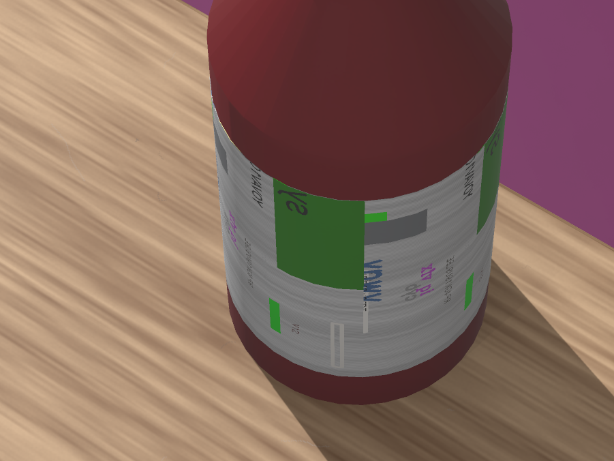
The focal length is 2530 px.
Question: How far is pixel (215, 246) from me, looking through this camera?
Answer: approx. 64.9cm

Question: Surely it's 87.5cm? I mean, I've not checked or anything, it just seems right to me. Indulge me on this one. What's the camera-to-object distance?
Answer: approx. 64.9cm

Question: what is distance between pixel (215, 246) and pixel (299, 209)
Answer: approx. 10.1cm

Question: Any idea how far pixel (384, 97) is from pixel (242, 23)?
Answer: approx. 3.5cm

